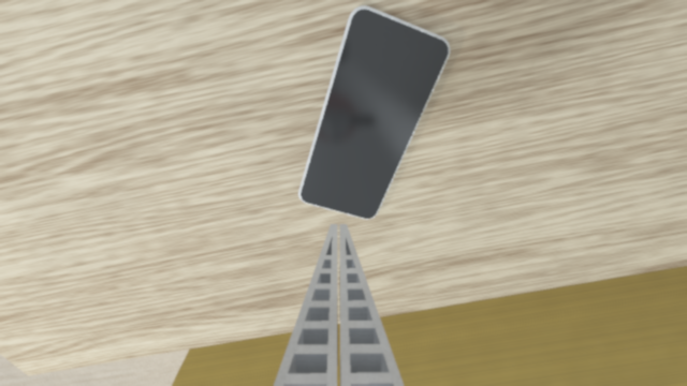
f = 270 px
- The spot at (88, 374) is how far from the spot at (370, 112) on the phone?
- 2656 mm
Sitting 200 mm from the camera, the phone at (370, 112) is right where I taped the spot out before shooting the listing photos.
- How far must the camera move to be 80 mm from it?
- 120 mm
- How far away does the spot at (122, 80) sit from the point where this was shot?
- 192 mm
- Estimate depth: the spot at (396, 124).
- 205 mm
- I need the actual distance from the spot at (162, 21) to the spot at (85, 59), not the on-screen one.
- 63 mm
